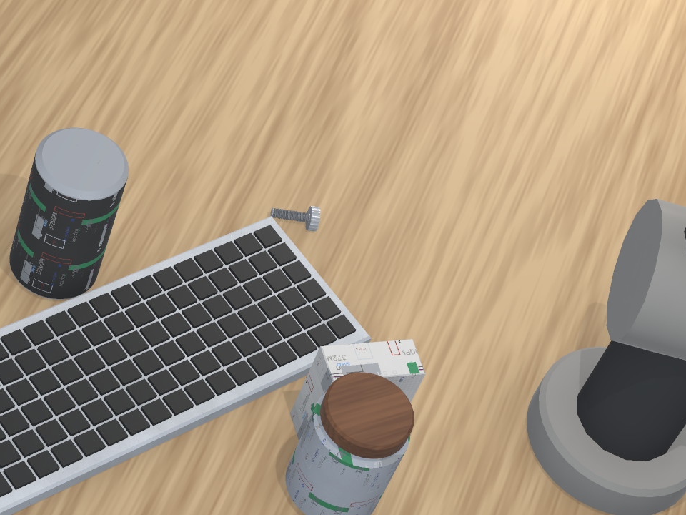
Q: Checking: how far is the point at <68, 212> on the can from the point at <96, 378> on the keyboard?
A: Approx. 0.4 ft
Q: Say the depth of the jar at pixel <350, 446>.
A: Approx. 4.7 ft
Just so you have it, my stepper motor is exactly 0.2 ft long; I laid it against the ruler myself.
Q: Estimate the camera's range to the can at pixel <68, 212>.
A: Approx. 4.8 ft
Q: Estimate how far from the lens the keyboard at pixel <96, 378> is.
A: Approx. 4.9 ft
